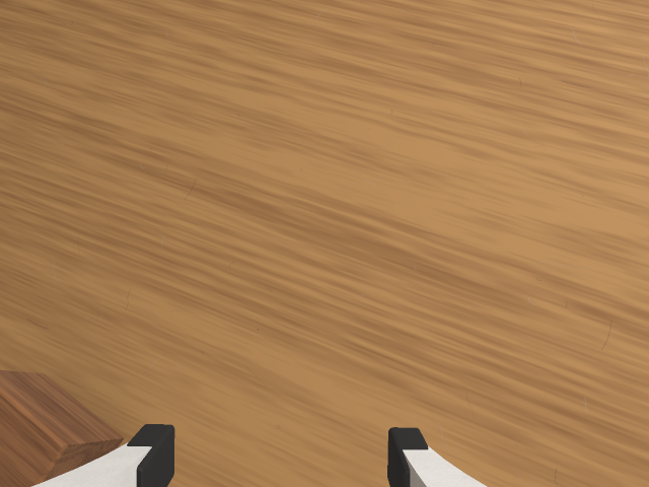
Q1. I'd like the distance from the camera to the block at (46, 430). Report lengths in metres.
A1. 0.197

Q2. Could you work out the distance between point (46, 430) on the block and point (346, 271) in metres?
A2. 0.14

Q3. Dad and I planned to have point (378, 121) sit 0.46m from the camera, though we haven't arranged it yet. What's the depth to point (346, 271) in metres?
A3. 0.244

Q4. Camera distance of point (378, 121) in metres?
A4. 0.265

